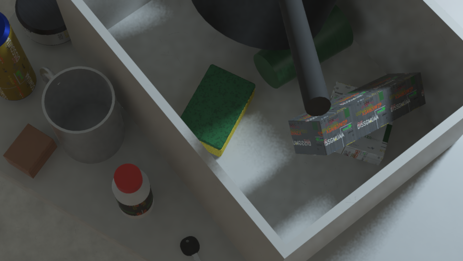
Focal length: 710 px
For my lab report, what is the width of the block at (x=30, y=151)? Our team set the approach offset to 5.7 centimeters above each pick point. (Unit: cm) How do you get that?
Depth ≈ 85.5 cm
Opposite edges: (15, 139), (45, 162)
Span in pixels = √((45 - 15)² + (162 - 139)²) = 38 px
Real span = depth · span in pixels / focal length = 85.5 · 38 / 710 = 4.6 cm
